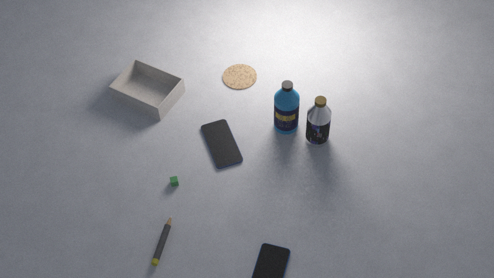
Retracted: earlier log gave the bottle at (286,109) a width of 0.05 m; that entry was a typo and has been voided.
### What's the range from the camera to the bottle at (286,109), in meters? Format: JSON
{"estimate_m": 1.59}

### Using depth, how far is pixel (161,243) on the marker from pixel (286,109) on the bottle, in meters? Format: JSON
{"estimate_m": 0.47}

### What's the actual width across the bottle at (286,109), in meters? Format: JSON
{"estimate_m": 0.07}

